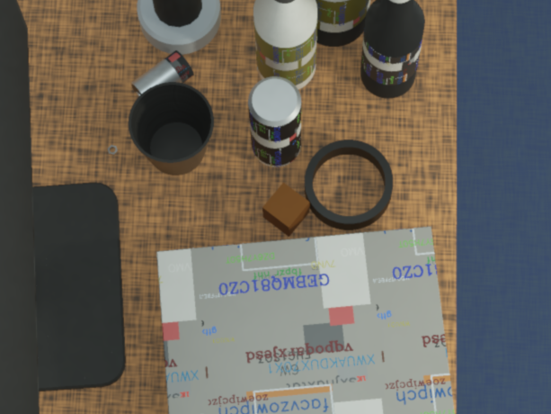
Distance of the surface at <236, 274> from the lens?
Around 1.69 metres.
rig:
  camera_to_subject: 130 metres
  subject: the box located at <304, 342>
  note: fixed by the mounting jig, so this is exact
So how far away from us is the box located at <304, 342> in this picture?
About 1.67 metres, going by the photo. Is 130 metres a typo?
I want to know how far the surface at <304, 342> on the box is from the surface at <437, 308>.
0.14 metres
